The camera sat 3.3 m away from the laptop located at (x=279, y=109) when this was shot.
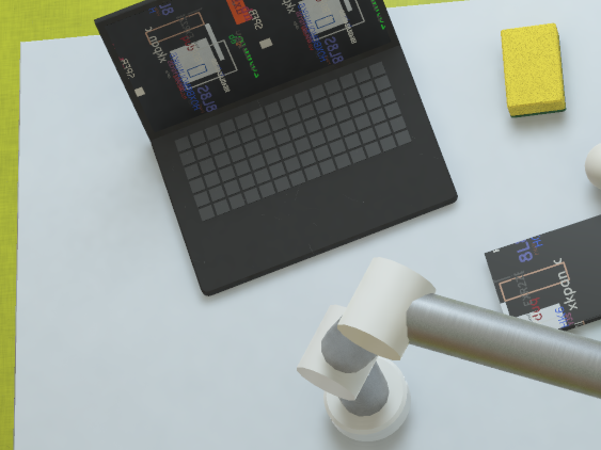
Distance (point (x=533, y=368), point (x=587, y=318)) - 0.4 m.
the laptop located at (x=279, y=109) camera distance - 3.3 m.
